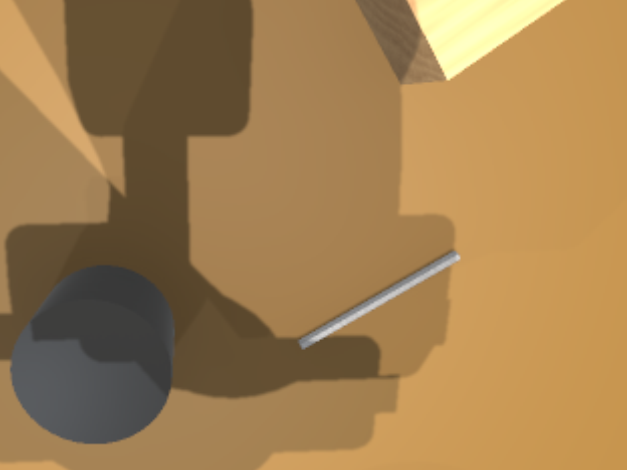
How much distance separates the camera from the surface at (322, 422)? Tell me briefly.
The depth is 16.2 cm.

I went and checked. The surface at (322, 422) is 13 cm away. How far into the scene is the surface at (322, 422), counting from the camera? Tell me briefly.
13 cm.

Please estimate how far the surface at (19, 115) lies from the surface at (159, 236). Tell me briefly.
It comes to 3.4 cm.

